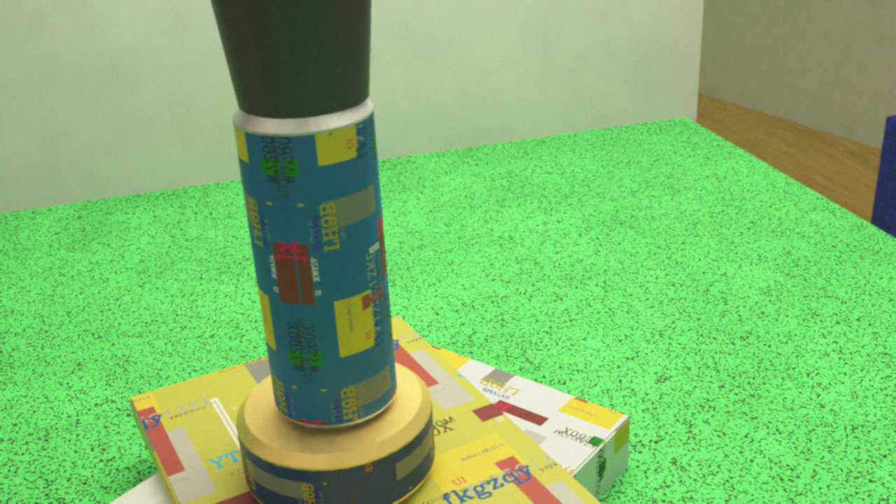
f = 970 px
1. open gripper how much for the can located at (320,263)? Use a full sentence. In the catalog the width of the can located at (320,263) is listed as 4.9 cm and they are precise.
Edge to edge, the can located at (320,263) spans 4.9 cm.
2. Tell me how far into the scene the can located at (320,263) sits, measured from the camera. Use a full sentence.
The can located at (320,263) is at a depth of 35.5 cm.
